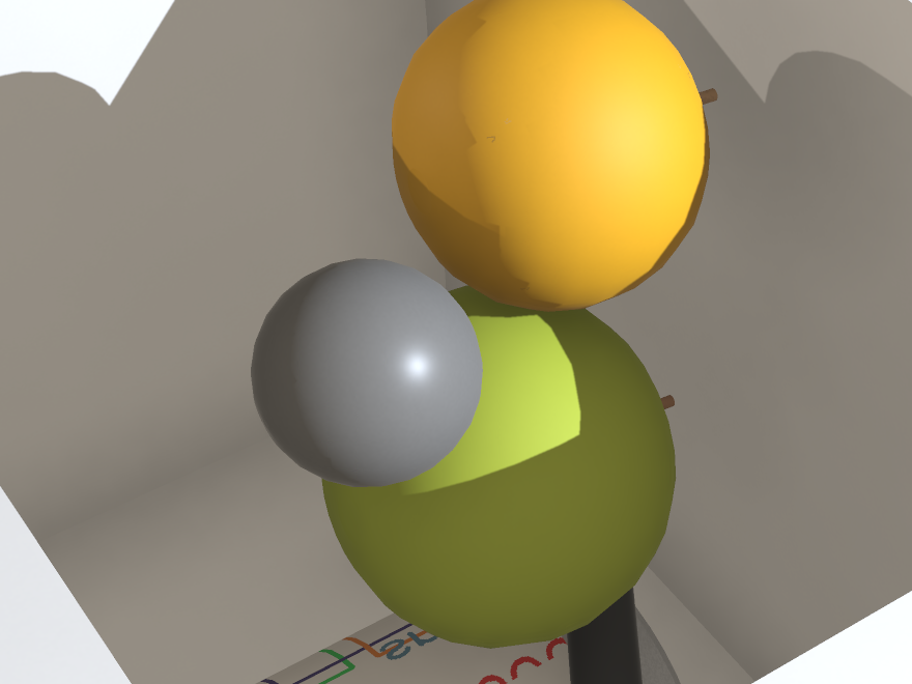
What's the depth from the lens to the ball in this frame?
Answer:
about 33.2 cm
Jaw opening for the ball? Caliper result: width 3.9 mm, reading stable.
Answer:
That 3.9 mm doesn't fit this picture. I'd estimate 3.9 cm.
